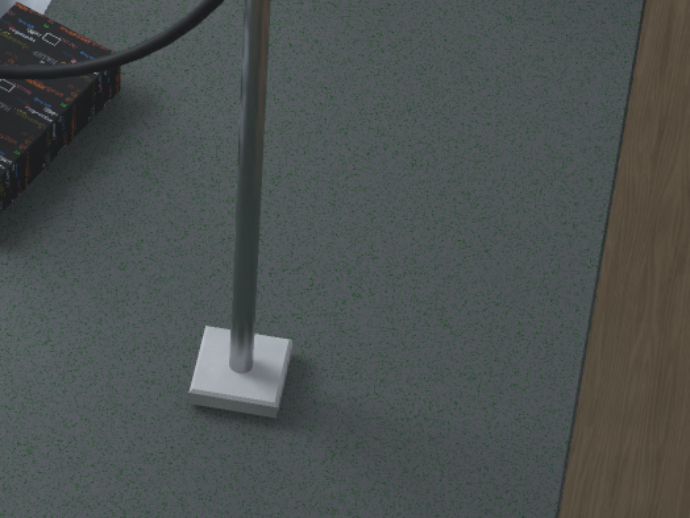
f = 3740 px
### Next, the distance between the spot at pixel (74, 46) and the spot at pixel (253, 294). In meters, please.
0.29 m

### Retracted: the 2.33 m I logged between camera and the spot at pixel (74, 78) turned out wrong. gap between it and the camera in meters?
2.5 m

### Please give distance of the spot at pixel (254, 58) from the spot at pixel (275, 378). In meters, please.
0.29 m

